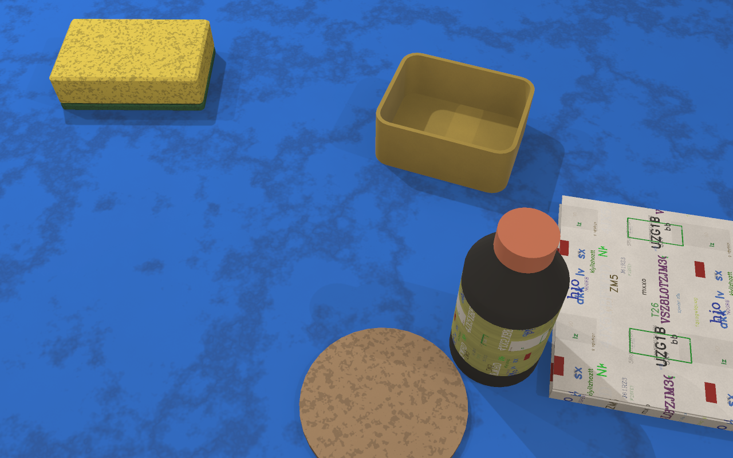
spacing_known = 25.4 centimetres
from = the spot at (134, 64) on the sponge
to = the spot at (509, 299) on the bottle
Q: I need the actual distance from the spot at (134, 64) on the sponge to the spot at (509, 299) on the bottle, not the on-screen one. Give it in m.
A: 0.254 m.
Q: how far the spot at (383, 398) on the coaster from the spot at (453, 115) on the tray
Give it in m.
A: 0.175 m.
